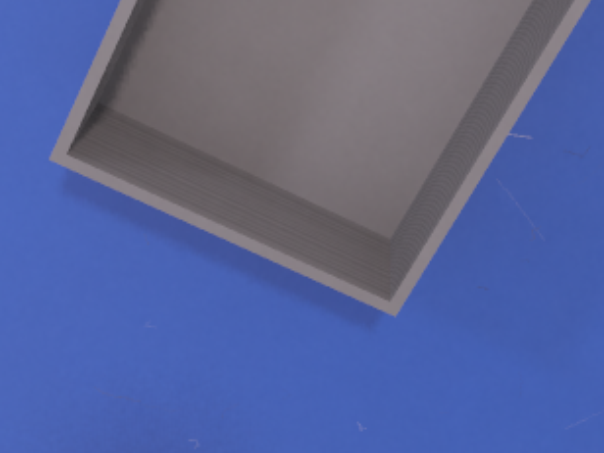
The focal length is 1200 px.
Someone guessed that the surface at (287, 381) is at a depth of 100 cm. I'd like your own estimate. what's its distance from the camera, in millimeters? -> around 467 millimeters
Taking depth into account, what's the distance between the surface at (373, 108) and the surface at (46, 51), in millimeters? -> around 112 millimeters
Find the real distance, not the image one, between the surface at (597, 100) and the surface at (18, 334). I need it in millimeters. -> around 231 millimeters
